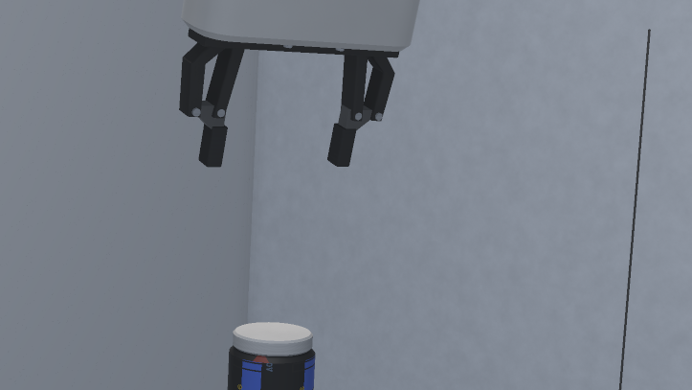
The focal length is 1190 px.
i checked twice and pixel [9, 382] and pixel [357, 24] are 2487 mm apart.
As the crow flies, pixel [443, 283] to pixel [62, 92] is 1047 mm.
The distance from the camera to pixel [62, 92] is 2825 mm.
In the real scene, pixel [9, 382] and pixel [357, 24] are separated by 2487 mm, point to point.
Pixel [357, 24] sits 513 mm from the camera.
